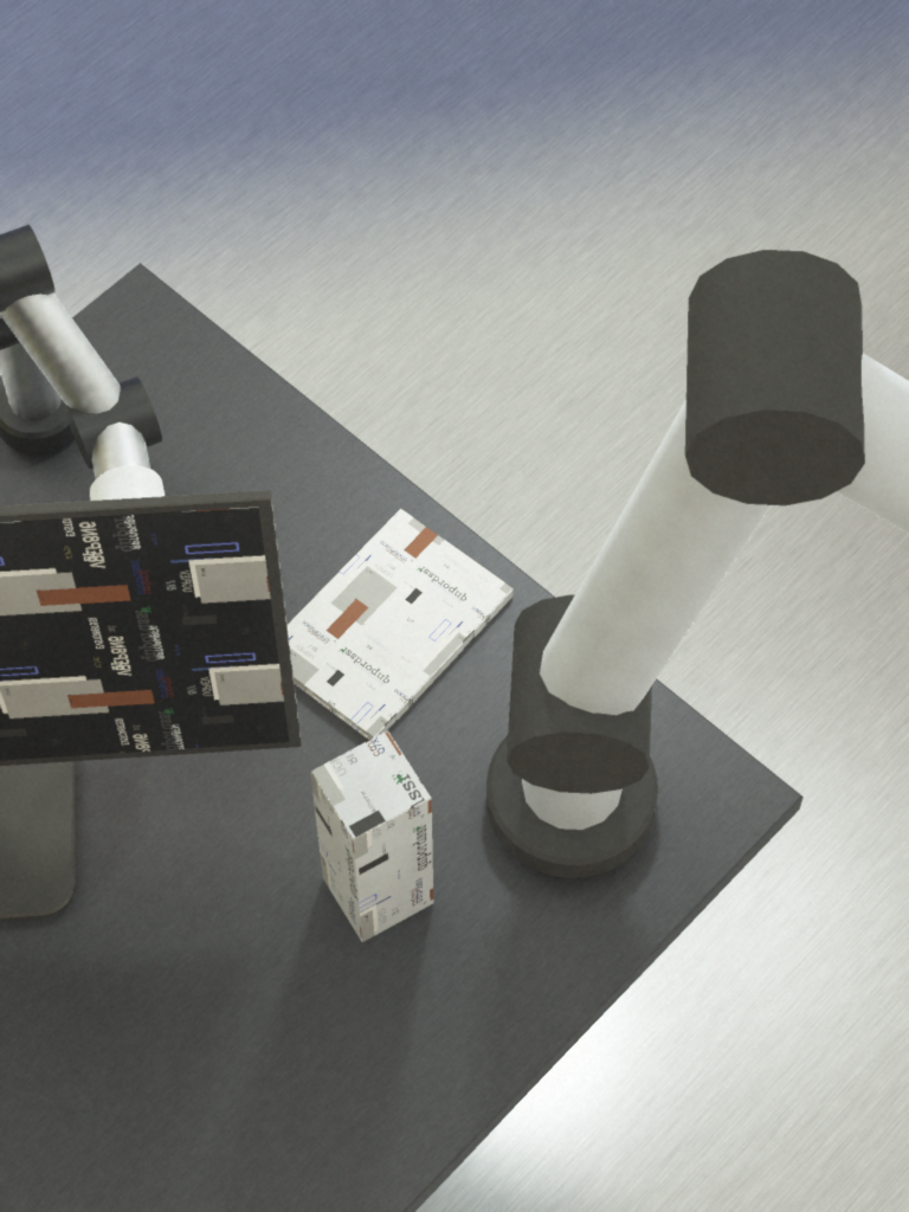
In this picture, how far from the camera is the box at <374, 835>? 1.9m
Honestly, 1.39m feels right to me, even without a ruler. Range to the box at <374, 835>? 1.9m
